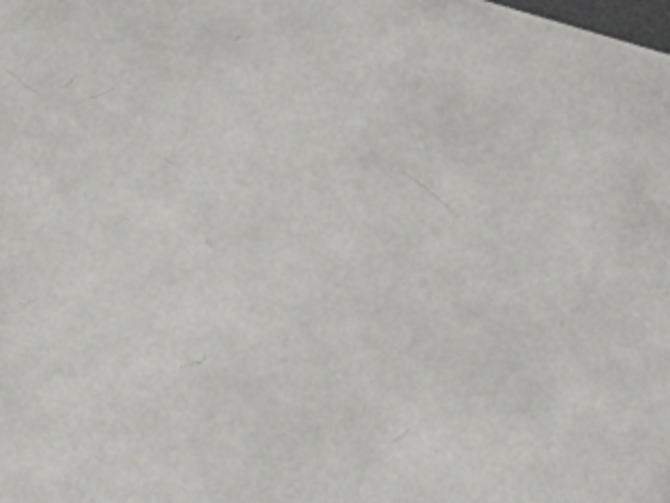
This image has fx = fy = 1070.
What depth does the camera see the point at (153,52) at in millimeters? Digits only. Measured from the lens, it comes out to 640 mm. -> 640
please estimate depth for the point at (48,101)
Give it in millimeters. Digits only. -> 617
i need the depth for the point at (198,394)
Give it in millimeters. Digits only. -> 532
